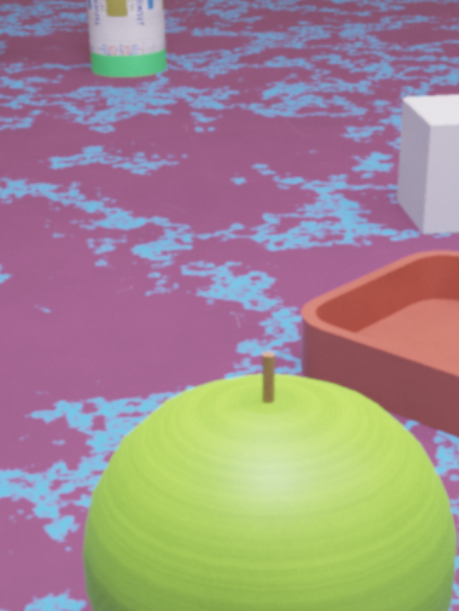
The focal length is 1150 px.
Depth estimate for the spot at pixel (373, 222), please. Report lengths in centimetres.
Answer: 55.4 cm.
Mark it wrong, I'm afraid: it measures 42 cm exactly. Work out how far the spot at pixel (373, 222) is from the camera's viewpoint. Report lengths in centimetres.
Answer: 42 cm.
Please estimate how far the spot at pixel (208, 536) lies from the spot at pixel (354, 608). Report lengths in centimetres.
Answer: 2.3 cm.
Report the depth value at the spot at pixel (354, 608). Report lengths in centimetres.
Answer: 15.6 cm.
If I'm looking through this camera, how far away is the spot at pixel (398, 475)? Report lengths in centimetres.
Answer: 16.7 cm.
